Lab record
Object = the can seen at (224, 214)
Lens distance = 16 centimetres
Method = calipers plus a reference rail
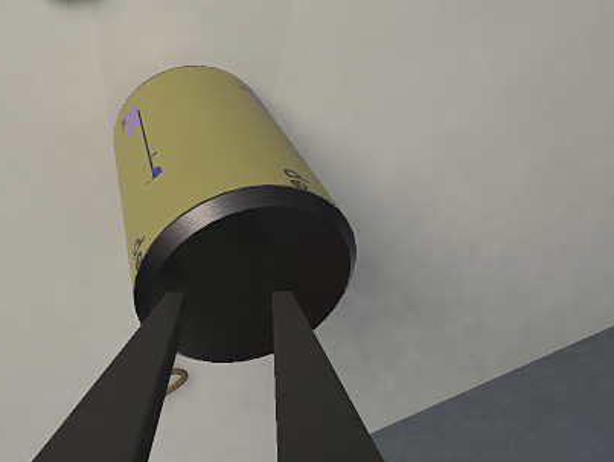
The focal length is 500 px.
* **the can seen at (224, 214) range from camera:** 16 centimetres.
